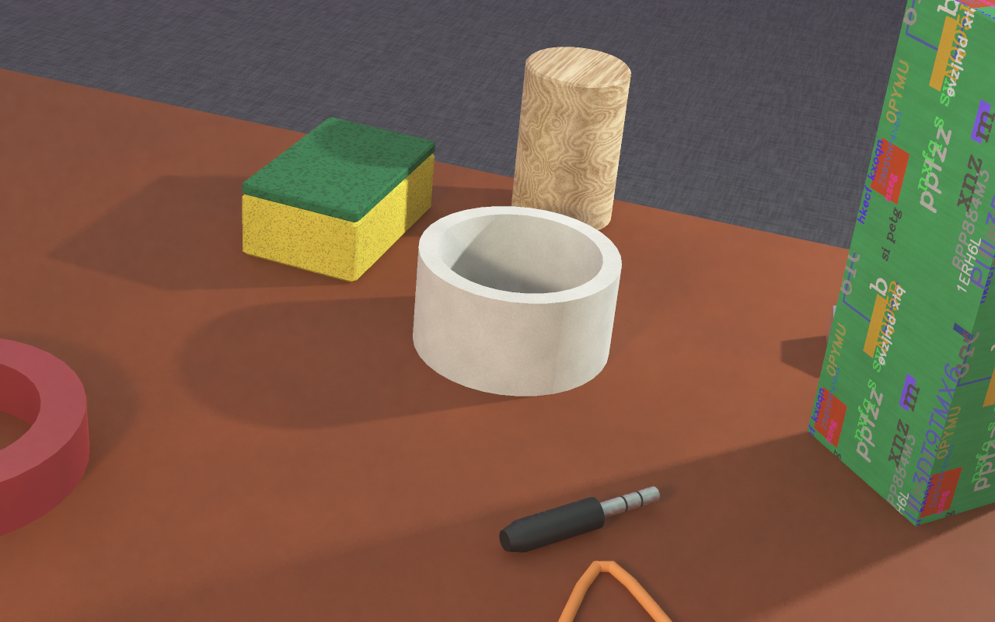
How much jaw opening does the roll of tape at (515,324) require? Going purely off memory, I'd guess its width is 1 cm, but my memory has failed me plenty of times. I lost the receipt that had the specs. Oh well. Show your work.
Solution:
Distance ~ 66.3 cm
Endpoints: (416, 292), (614, 310)
Apparent size = sqrt((614 - 416)**2 + (310 - 292)**2) = 199 px
Focal length ~ 1470 px
Actual size = distance * apparent size / focal length = 66.3 * 199 / 1470 = 9.0 cm
